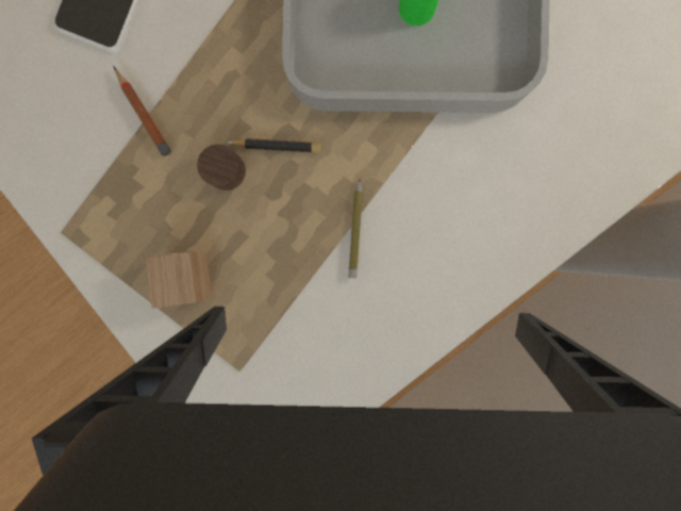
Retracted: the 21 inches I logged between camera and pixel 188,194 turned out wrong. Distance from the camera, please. 15.8 inches
